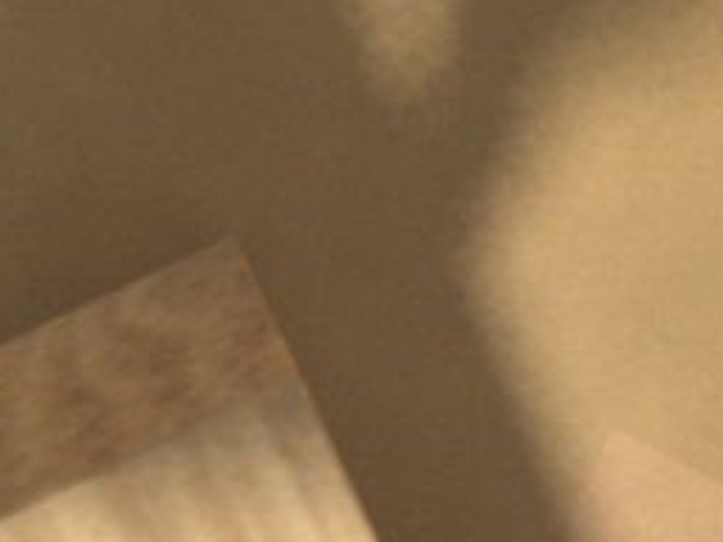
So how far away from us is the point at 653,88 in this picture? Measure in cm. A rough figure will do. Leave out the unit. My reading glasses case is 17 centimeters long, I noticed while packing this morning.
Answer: 17
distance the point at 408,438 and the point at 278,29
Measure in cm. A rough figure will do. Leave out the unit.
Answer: 5
